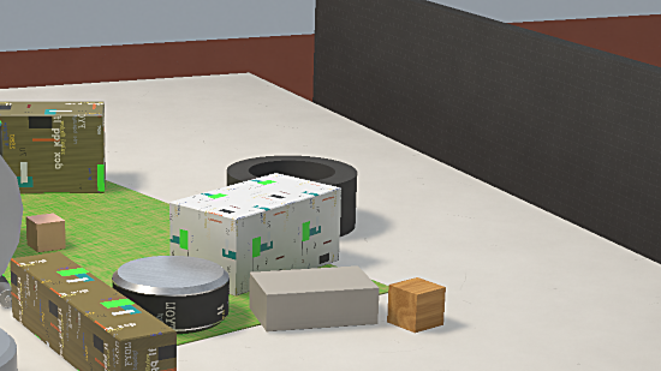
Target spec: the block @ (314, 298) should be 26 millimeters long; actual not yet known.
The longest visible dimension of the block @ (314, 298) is 94 millimeters.
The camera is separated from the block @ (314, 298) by 1123 millimeters.
